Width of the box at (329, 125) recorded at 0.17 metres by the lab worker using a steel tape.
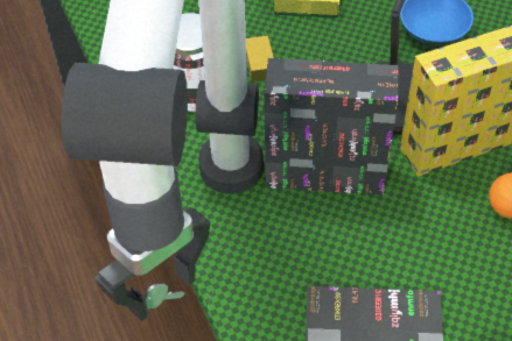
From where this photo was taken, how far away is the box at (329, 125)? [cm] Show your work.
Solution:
Physical span: about 17.0 cm (given)
Edges: (265, 122), (392, 130)
Span in pixels = sqrt((392 - 265)^2 + (130 - 122)^2) = 127 px
Focal length: about 960 px
Distance from the camera = focal length * physical span / span in pixels = 960 * 17.0 / 127 = 128.5 cm
